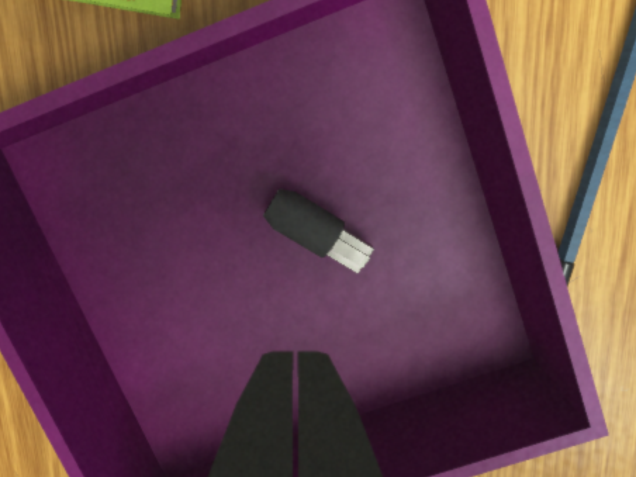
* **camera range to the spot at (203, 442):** 266 millimetres
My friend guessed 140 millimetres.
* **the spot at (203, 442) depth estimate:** 266 millimetres
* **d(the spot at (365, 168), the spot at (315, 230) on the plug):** 32 millimetres
